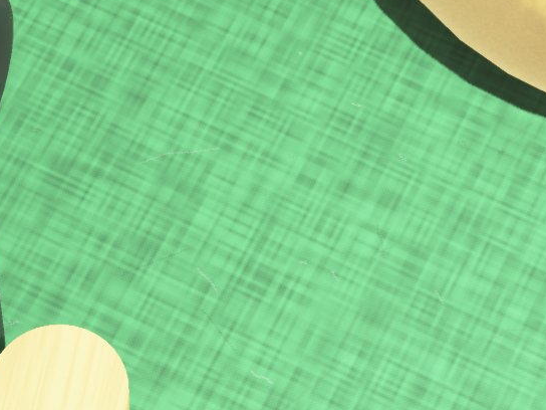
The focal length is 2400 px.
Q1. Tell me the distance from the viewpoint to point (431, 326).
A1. Depth: 556 mm.

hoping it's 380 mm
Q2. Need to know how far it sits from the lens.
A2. Roughly 556 mm.

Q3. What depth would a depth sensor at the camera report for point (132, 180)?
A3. Roughly 568 mm.

